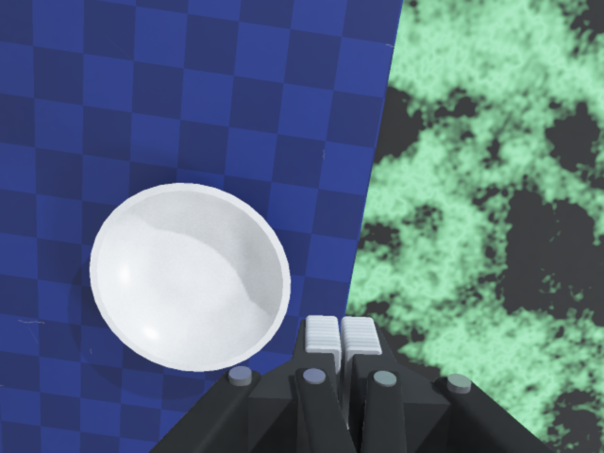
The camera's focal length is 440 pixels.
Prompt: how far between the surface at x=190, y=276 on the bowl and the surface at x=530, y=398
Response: 172 millimetres.

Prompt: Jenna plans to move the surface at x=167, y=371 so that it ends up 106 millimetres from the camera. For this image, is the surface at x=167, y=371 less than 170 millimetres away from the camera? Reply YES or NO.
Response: NO.

